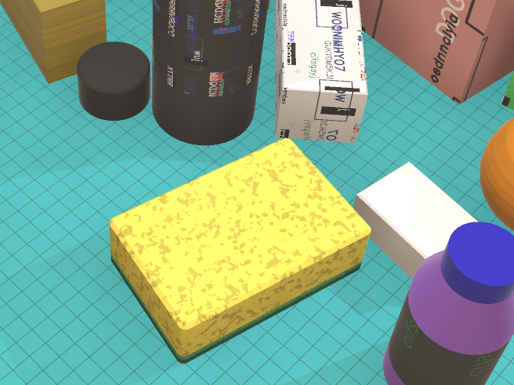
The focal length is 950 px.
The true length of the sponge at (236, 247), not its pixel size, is 11 cm.
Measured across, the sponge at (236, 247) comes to 8 cm.
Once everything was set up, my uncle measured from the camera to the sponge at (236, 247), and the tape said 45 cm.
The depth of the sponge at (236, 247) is 45 cm.
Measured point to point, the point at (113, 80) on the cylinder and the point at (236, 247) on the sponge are 13 cm apart.
